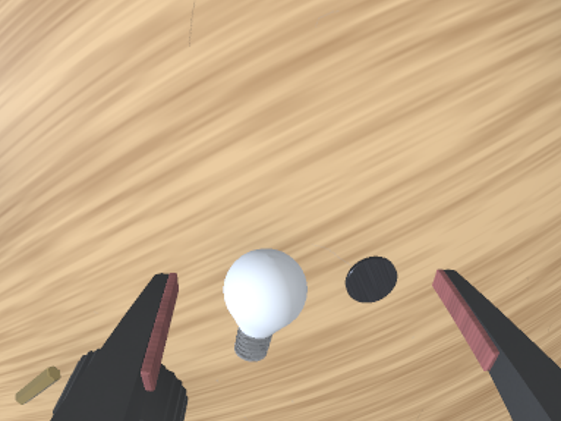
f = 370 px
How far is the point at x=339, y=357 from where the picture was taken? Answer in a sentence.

The distance between the lens and the point at x=339, y=357 is 146mm.

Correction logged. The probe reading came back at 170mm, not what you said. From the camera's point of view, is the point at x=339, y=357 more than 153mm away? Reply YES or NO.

YES

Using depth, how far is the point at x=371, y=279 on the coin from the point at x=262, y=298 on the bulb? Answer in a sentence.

The vector from the point at x=371, y=279 on the coin to the point at x=262, y=298 on the bulb has a length of 53mm.

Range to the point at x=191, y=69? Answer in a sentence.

The distance between the lens and the point at x=191, y=69 is 115mm.

